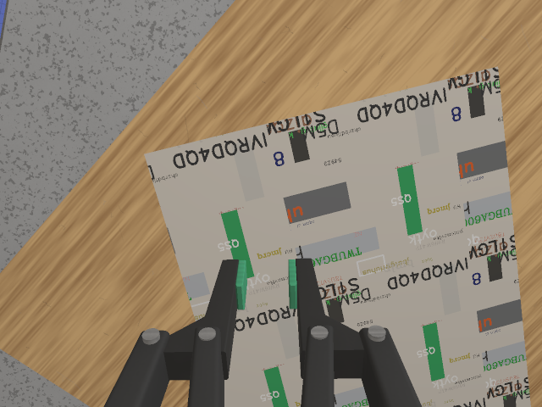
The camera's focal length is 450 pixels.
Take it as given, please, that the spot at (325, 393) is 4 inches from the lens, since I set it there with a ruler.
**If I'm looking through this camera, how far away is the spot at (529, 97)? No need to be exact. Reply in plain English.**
The spot at (529, 97) sits 11 inches from the camera.

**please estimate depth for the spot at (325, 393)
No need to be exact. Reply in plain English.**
The distance from the camera to the spot at (325, 393) is 4 inches.

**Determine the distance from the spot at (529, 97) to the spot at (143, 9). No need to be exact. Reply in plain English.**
The spot at (529, 97) and the spot at (143, 9) are 9 inches apart.

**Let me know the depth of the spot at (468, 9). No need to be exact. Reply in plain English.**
The range from the camera to the spot at (468, 9) is 10 inches.

